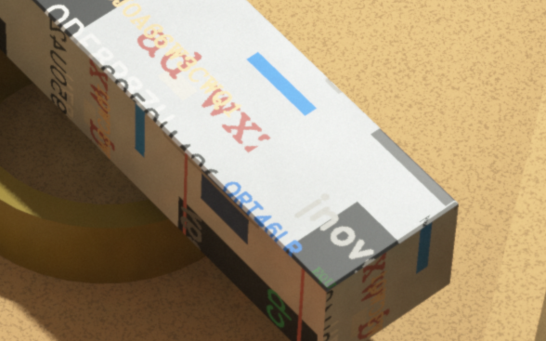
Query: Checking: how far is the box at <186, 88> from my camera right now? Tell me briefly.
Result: Depth: 4 ft.
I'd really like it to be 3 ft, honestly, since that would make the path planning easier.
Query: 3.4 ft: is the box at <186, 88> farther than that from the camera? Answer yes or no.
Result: Yes.
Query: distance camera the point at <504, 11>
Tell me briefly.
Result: Close to 4.4 ft.
